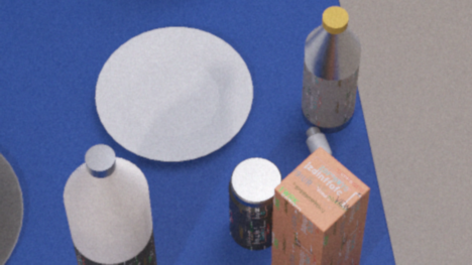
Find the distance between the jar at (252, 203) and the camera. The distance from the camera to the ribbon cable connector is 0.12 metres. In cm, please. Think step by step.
Physical size ~ 5.0 cm
Endpoints: (229, 199), (272, 206)
Size in the image = sqrt((272 - 229)**2 + (206 - 199)**2) = 44 px
Focal length ~ 1530 px
Distance = focal length * physical size / size in the image = 1530 * 5.0 / 44 = 173.9 cm
